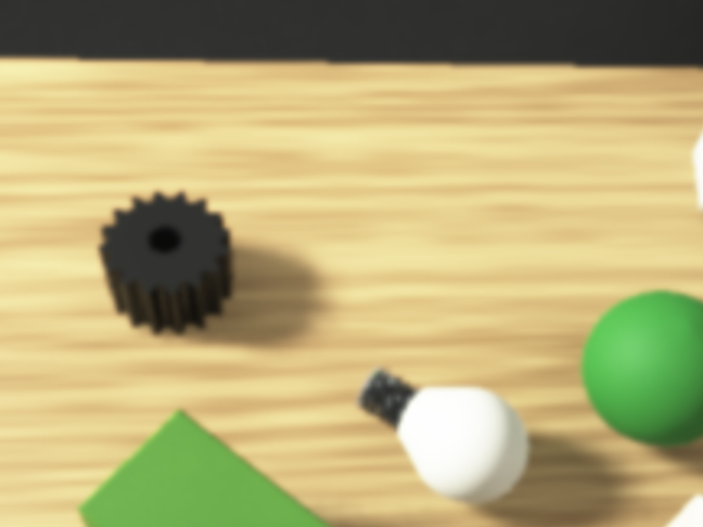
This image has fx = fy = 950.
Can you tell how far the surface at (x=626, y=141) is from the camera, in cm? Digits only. 33.7
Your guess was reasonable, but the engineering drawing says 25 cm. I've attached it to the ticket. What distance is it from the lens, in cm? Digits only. 25
